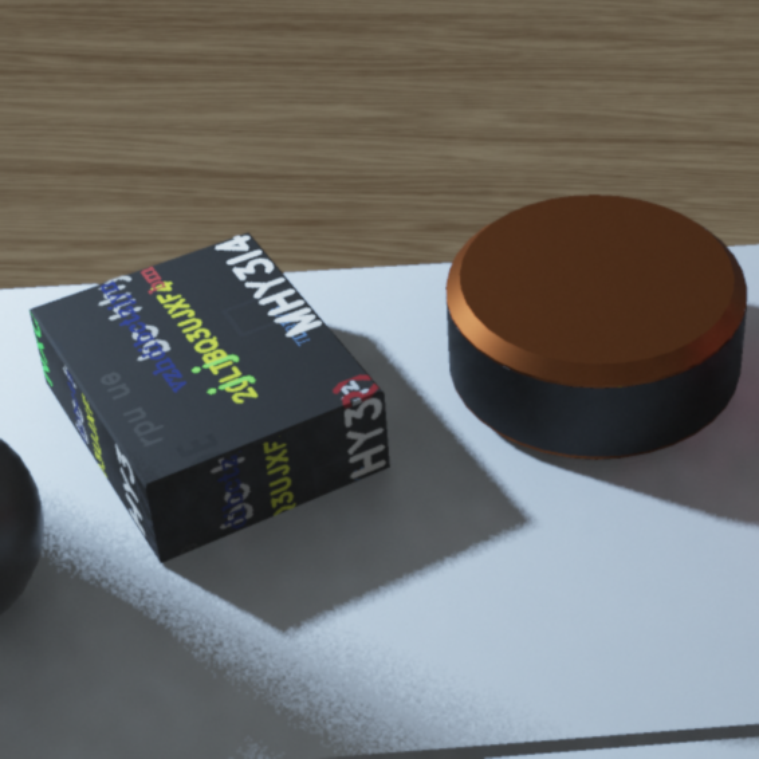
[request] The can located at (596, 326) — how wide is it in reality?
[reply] 8.2 cm.
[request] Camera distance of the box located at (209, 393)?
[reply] 47.8 cm.
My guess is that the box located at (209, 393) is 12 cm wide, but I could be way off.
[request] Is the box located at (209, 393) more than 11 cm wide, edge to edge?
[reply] No.
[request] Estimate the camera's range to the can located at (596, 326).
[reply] 48.9 cm.
